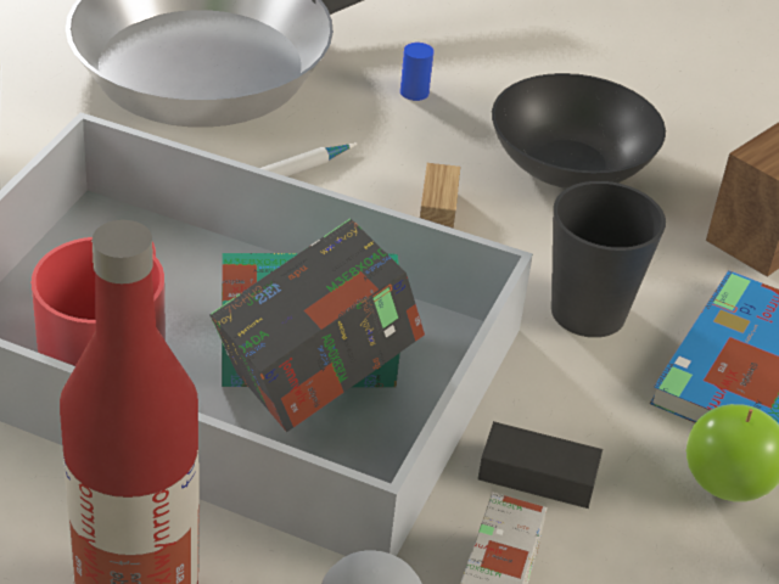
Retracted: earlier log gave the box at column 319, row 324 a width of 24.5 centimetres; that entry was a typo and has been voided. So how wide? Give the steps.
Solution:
Distance ≈ 103.6 cm
Endpoints: (241, 377), (398, 267)
Size in the image = √((398 − 241)² + (377 − 267)²) = 192 px
Focal length ≈ 1590 px
Actual size = distance × size in the image ÷ focal length = 103.6 × 192 ÷ 1590 = 12.5 cm
